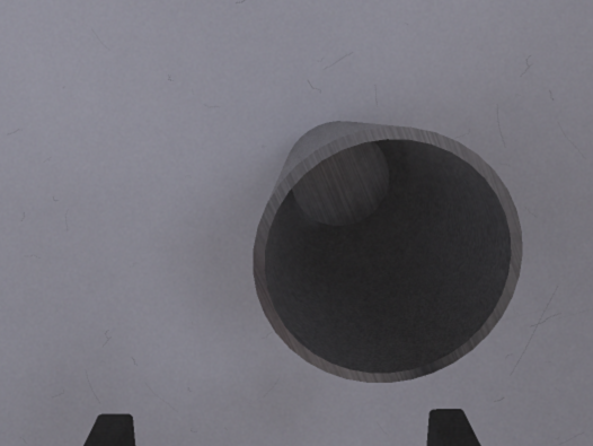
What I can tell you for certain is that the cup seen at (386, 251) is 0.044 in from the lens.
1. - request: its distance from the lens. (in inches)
I think there's been a mix-up: it looks like 8.5 in, not 0.044 in.
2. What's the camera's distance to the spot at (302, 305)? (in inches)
Roughly 6.7 in
